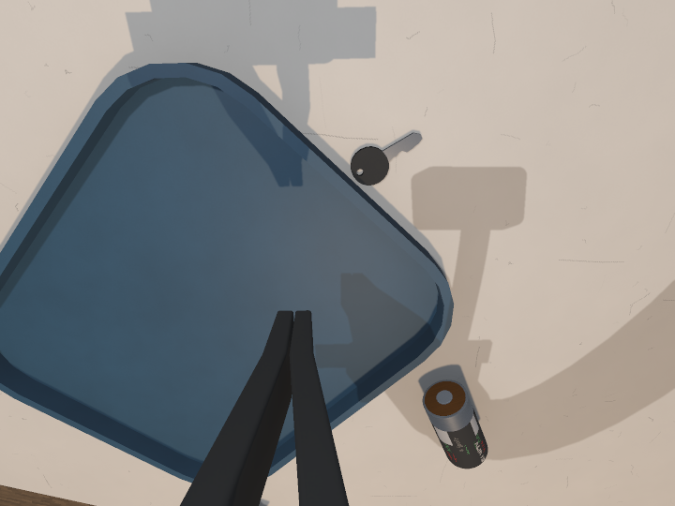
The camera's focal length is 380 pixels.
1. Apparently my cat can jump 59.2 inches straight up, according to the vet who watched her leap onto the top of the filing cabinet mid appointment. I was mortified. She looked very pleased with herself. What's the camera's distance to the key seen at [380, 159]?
The distance from the camera to the key seen at [380, 159] is 8.3 inches.
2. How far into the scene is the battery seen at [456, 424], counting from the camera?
The battery seen at [456, 424] has a depth from the camera of 10.4 inches.
